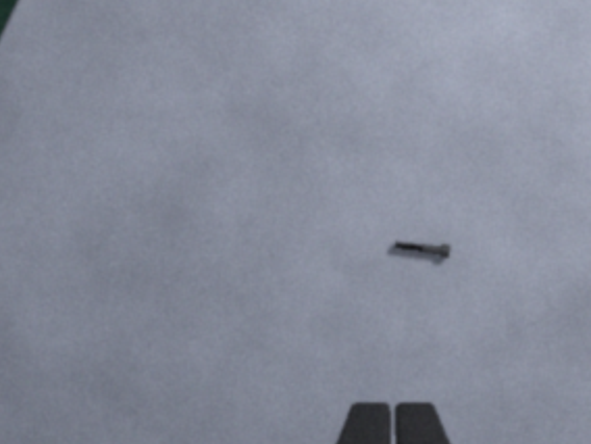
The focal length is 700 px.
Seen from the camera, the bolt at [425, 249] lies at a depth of 31.5cm.
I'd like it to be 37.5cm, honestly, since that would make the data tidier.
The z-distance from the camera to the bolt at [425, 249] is 31.5cm.
